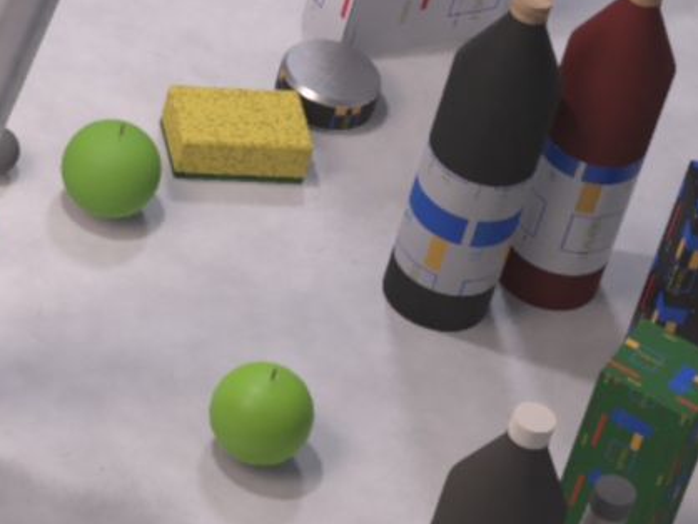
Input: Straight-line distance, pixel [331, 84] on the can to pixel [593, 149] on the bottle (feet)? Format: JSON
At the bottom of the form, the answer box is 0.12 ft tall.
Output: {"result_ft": 1}
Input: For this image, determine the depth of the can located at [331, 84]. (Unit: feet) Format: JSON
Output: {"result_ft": 13}
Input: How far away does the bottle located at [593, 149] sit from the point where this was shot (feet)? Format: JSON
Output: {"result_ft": 12}
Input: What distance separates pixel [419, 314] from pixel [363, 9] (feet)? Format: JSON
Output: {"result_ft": 1}
